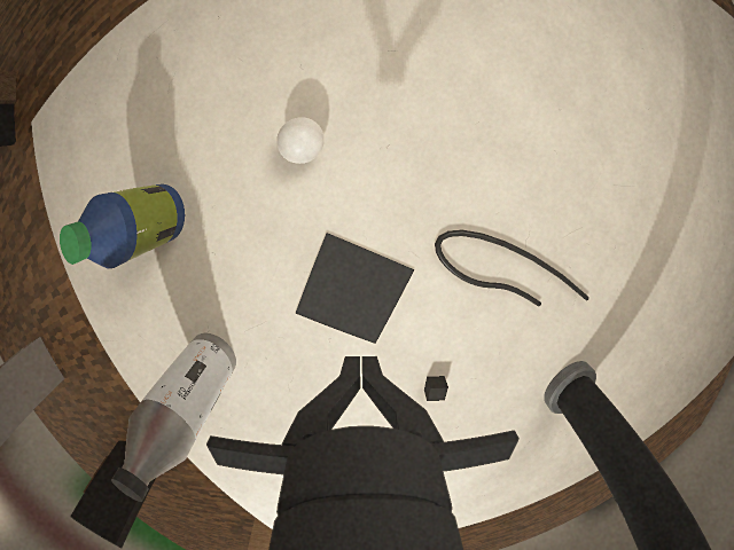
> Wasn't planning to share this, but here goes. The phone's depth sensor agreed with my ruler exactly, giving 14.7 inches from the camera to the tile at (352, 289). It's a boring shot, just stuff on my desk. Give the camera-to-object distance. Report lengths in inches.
The depth is 14.7 inches.
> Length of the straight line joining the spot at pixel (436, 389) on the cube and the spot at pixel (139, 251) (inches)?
It comes to 17.1 inches.
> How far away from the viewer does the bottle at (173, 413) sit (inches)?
That's 9.9 inches.
